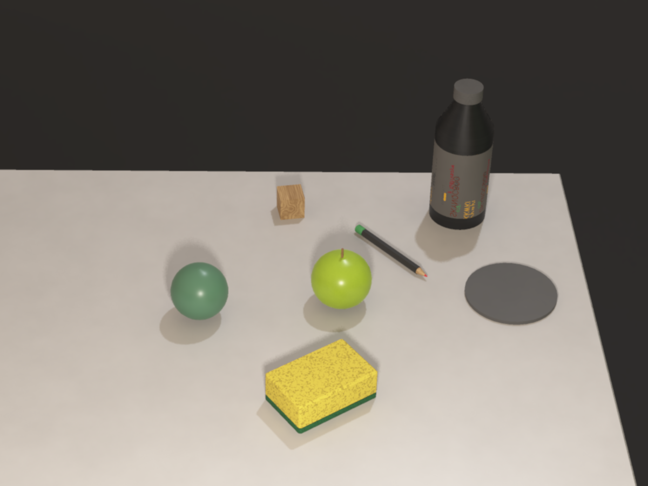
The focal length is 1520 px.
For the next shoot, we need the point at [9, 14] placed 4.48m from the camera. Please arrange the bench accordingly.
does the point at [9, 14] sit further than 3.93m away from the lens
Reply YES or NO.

NO.

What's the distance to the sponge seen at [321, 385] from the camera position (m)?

1.38m.

